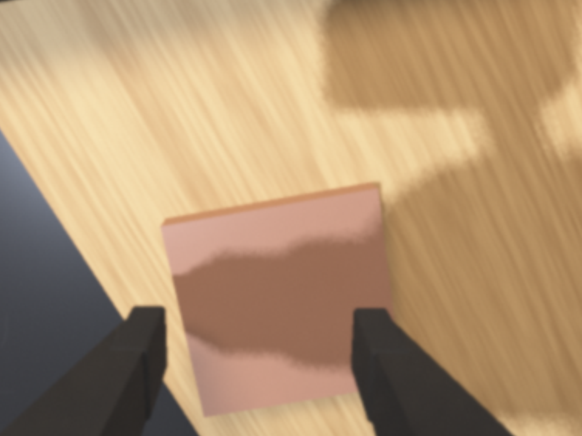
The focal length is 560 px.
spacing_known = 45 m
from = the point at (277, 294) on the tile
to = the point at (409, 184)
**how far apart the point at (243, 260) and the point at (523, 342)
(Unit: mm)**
They're about 85 mm apart.

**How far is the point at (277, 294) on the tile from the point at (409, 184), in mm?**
I think there's been a mix-up: it looks like 45 mm, not 45 m.

